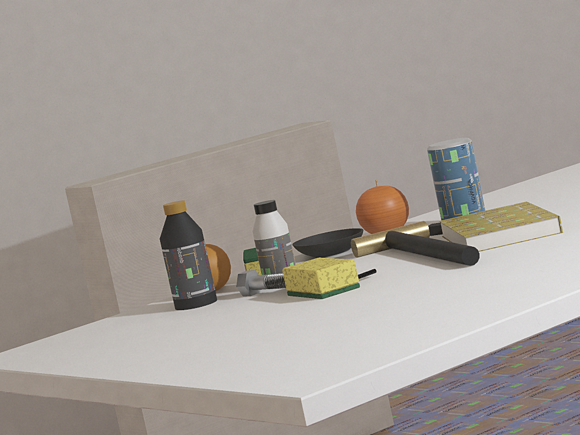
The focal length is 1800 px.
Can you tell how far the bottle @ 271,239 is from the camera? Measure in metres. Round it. about 2.4 metres
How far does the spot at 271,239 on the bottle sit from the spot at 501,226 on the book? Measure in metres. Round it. about 0.3 metres
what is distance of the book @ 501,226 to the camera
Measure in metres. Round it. about 2.4 metres
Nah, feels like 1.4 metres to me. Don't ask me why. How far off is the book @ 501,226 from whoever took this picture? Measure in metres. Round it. about 2.4 metres
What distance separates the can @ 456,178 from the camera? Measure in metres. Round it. about 2.6 metres
